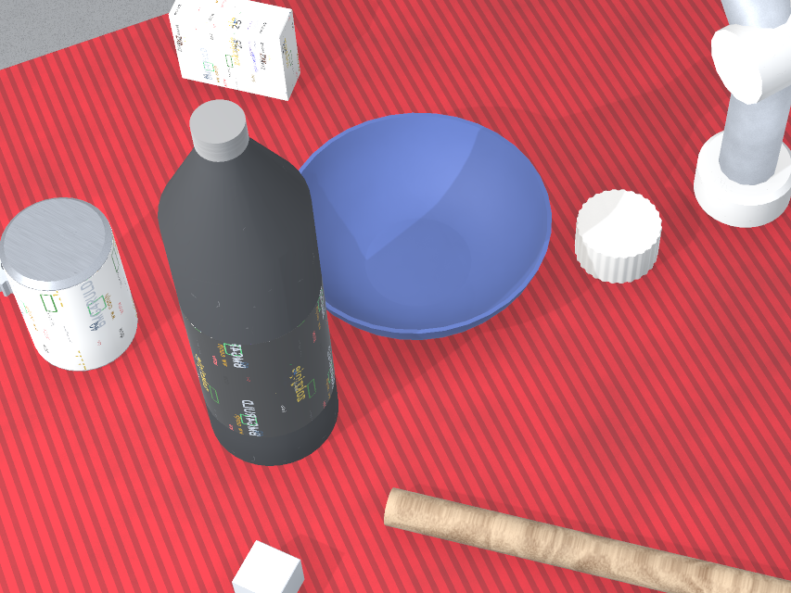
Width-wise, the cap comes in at 5.8 centimeters.
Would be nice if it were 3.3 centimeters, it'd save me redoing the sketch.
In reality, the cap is 5.8 centimeters wide.
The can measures 7.2 centimeters across.
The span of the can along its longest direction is 12.5 centimeters.
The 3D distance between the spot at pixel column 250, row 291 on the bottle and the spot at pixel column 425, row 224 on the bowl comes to 29.7 centimeters.
